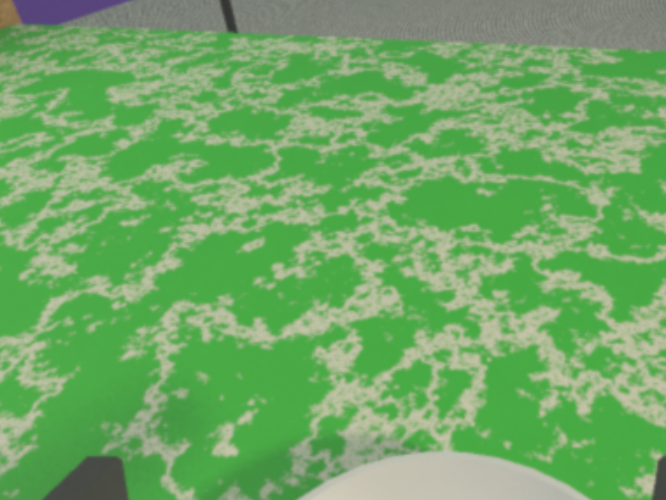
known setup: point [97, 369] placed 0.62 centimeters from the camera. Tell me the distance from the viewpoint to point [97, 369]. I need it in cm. Roughly 34.4 centimeters. The 0.62 centimeters figure must have the wrong number or unit.
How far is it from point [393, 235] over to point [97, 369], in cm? Just about 20.5 centimeters.
